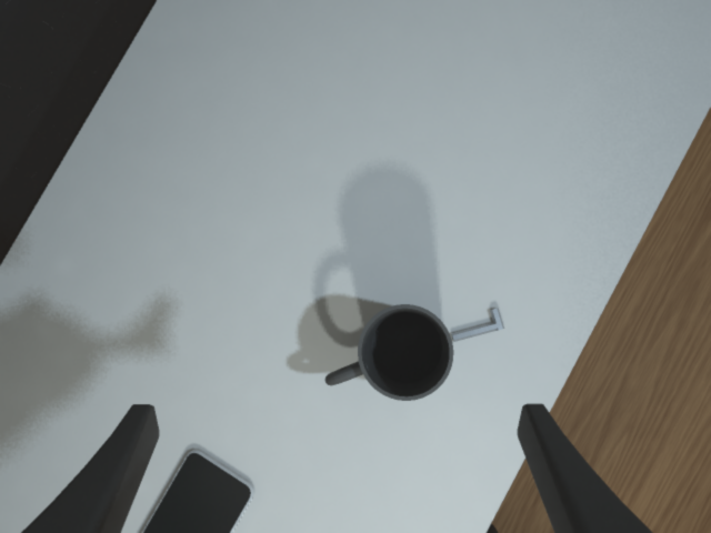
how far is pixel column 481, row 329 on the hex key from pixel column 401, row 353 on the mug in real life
~77 mm
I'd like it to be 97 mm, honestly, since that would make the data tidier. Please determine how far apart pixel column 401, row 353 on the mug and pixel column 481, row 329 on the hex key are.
~77 mm
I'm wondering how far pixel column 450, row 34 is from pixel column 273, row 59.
~180 mm
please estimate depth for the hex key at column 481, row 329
~506 mm
